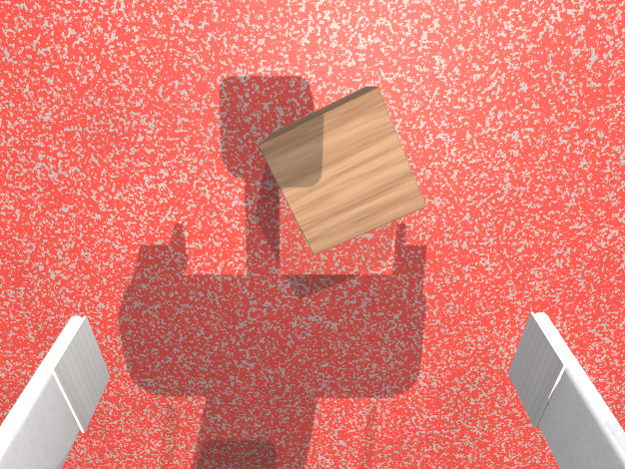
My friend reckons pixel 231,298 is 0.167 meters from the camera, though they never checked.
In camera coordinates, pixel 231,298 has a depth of 0.249 meters.
